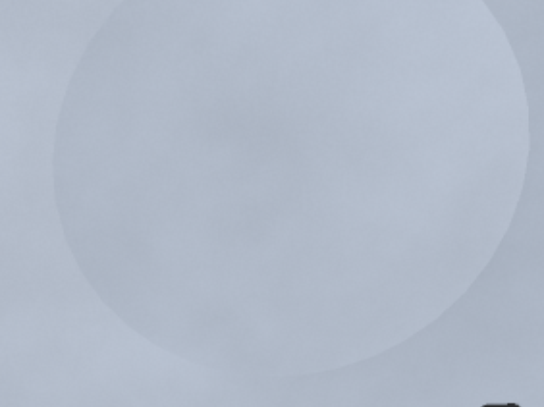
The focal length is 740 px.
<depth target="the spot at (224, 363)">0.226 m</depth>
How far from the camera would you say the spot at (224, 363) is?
0.226 m

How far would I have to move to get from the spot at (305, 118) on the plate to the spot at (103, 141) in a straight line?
~0.055 m

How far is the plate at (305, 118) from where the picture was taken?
~0.203 m

